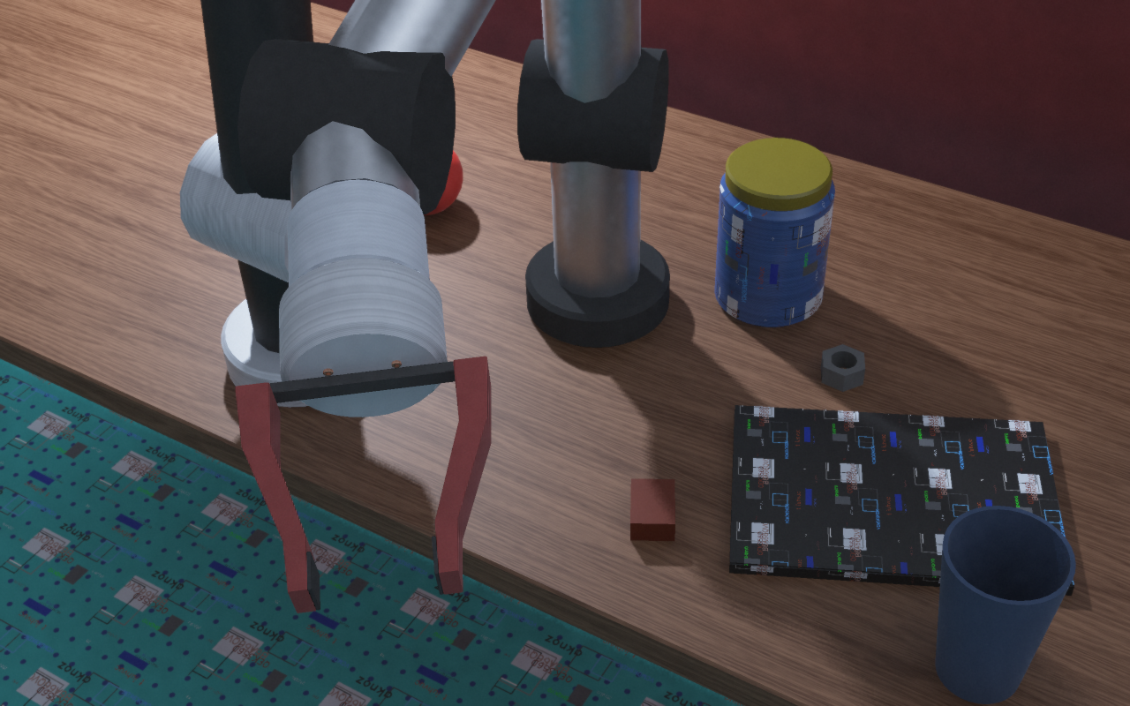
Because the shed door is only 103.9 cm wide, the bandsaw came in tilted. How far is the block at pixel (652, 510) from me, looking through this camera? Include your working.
True span ≈ 4.5 cm
Edges: (652, 479), (652, 540)
Apparent span = 540 - 479 = 61 px
Focal length ≈ 1460 px
Depth = focal length · true span / apparent span = 1460 · 4.5 / 61 = 107.7 cm
